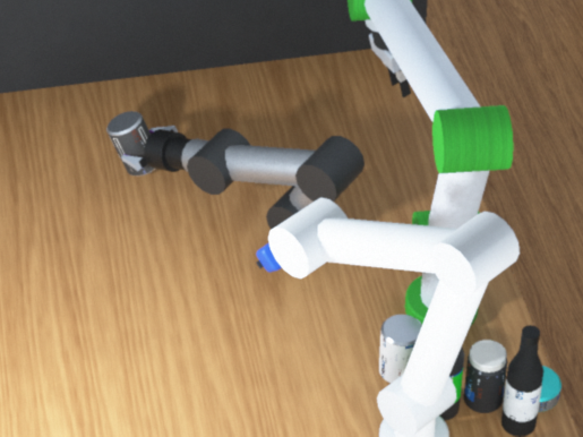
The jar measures 0.07 m across.
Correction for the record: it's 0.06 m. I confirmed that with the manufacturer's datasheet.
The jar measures 0.06 m across.
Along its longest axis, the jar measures 0.12 m.
